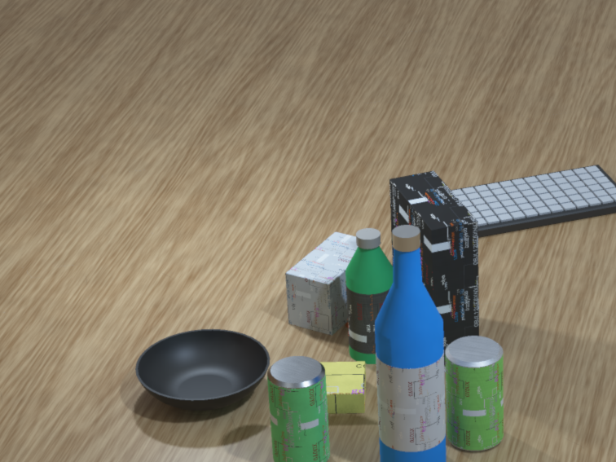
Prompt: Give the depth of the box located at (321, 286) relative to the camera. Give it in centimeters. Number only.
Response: 251

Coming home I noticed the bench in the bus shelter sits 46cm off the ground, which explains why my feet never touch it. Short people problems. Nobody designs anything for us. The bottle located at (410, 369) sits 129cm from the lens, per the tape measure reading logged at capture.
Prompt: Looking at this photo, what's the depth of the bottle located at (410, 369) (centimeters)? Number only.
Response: 129

